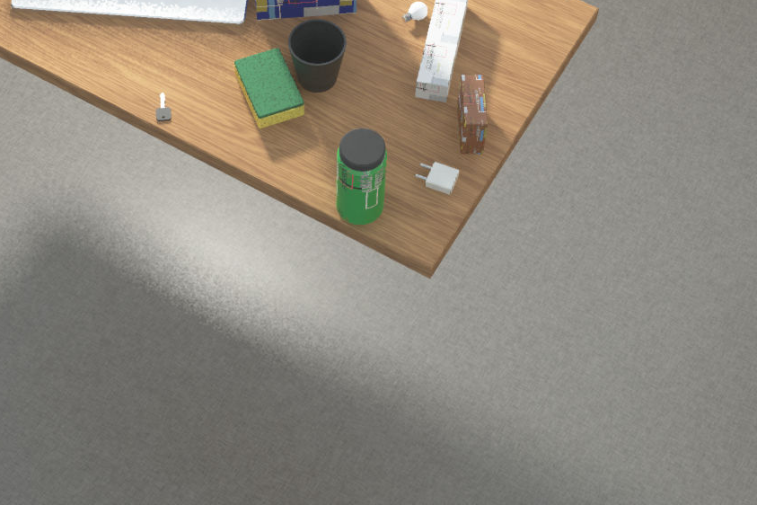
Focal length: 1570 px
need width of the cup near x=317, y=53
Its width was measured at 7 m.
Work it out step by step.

7 m can't be right, so I'll go by the picture.
Distance from the camera ≈ 221.6 cm
Opposite edges: (291, 55), (342, 55)
Apparent size = 342 - 291 = 51 px
Real size = distance from the camera × apparent size / focal length = 221.6 × 51 / 1570 = 7.2 cm
